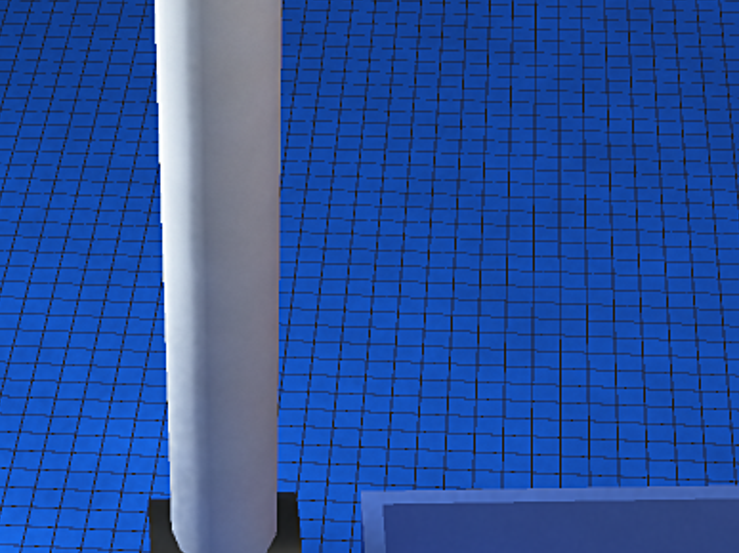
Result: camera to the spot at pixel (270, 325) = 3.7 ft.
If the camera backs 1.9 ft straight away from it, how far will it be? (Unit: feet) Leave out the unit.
5.6

